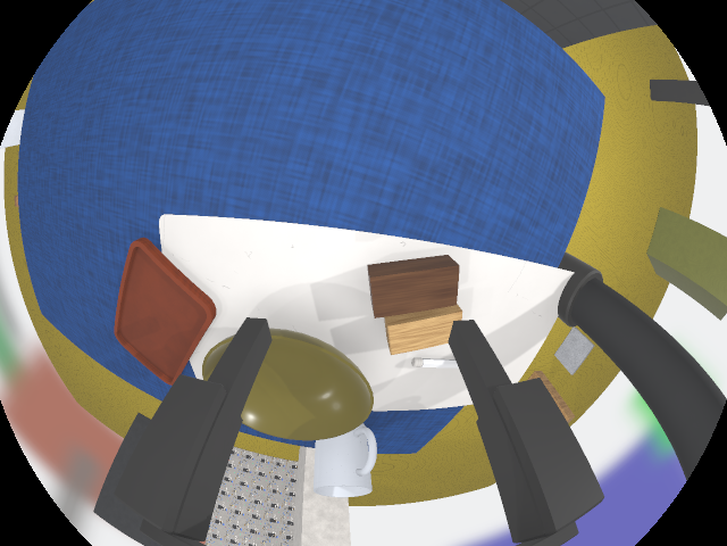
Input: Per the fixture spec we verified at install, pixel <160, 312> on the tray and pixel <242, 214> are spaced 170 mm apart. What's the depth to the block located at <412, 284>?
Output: 190 mm
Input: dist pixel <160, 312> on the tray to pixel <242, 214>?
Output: 170 mm
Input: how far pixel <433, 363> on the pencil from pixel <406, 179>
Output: 199 mm
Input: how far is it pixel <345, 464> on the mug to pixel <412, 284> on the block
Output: 243 mm
